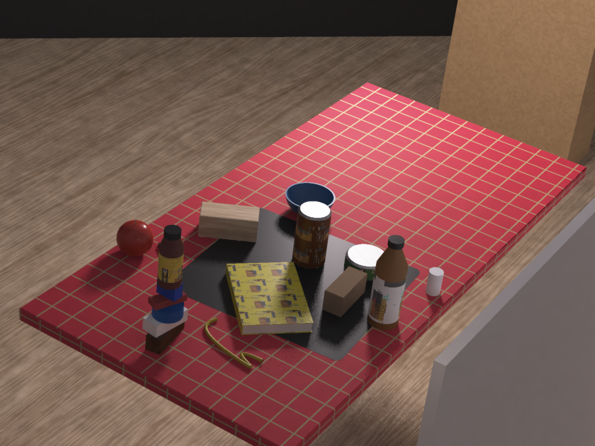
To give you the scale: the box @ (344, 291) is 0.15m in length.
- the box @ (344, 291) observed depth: 3.5m
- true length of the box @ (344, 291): 0.15m
